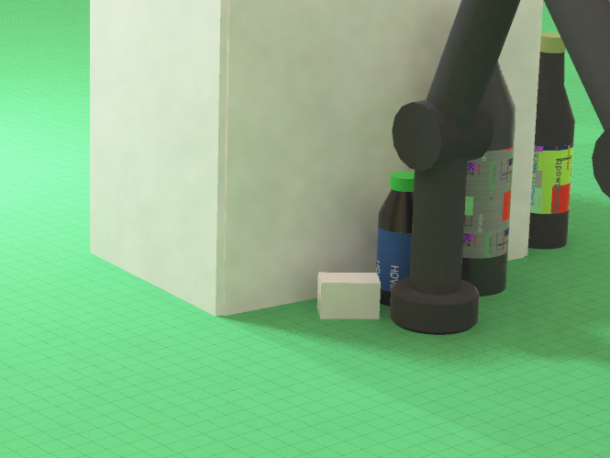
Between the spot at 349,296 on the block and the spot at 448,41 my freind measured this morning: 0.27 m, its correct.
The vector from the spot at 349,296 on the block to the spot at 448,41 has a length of 0.27 m.
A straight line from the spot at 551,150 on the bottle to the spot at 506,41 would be 0.15 m long.
